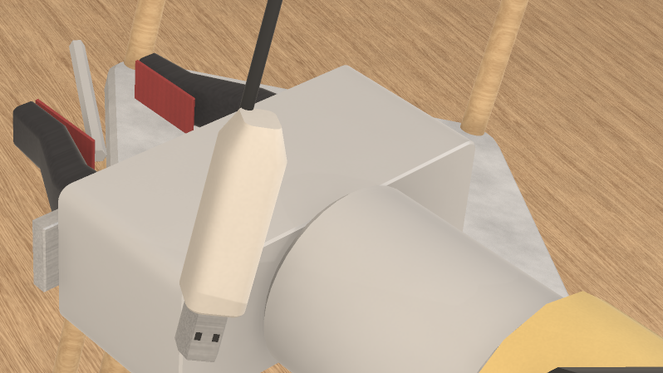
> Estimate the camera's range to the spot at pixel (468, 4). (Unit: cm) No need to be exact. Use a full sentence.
Relative to the camera, the spot at pixel (468, 4) sits at a depth of 383 centimetres.
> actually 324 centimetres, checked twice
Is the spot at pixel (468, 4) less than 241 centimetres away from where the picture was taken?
no
